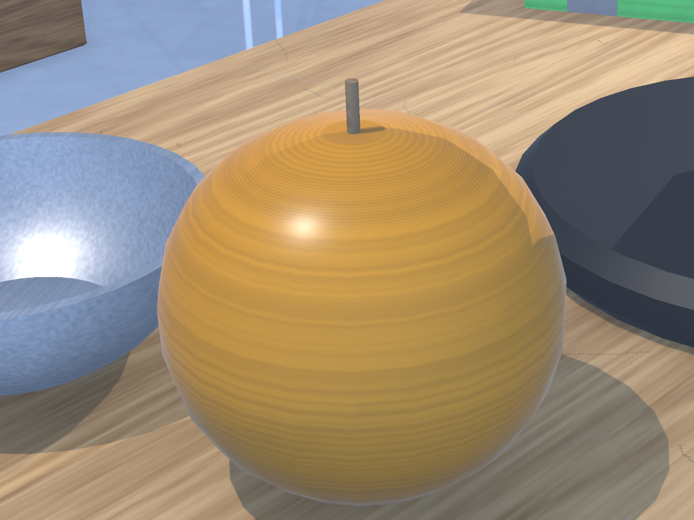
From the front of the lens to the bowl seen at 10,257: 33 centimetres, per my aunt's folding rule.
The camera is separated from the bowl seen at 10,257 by 33 centimetres.
